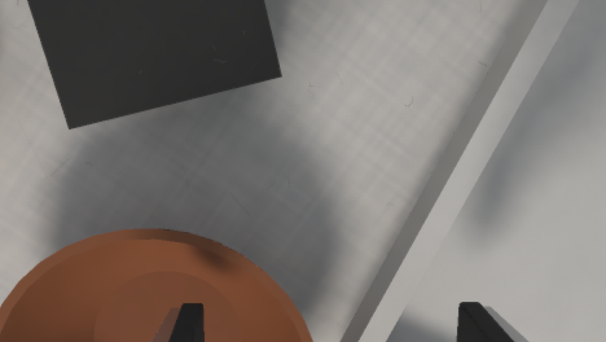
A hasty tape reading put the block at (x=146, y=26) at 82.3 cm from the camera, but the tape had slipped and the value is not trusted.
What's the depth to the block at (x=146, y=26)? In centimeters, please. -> ~12.5 cm.
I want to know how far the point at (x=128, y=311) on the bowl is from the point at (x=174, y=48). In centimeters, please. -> ~9.9 cm.
